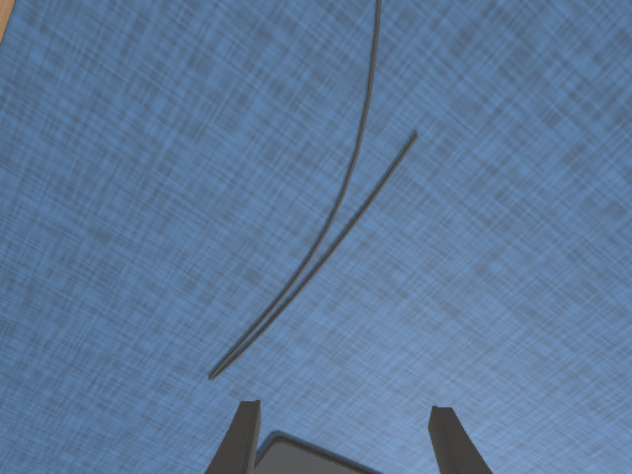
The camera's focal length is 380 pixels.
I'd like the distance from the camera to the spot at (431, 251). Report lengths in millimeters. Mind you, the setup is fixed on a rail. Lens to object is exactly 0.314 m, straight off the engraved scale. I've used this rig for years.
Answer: That's 314mm.
